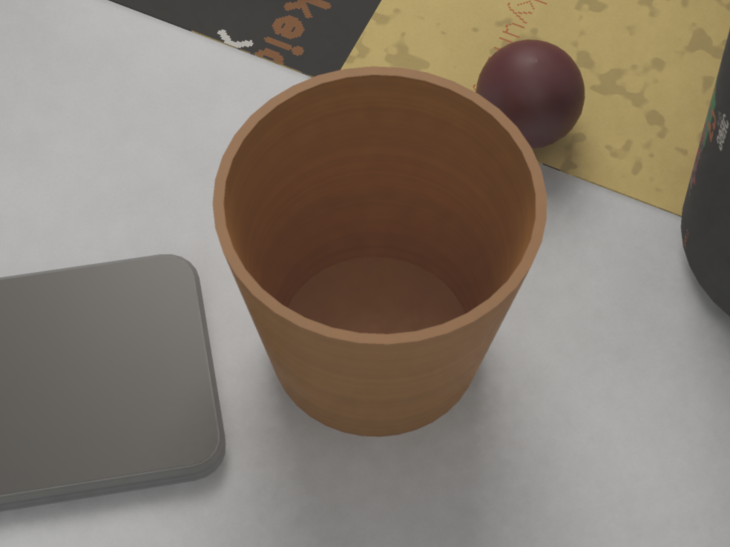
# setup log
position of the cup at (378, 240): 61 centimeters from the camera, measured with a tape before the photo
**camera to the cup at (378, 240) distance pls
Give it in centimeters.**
61

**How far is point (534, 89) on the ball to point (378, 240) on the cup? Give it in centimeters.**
6.7

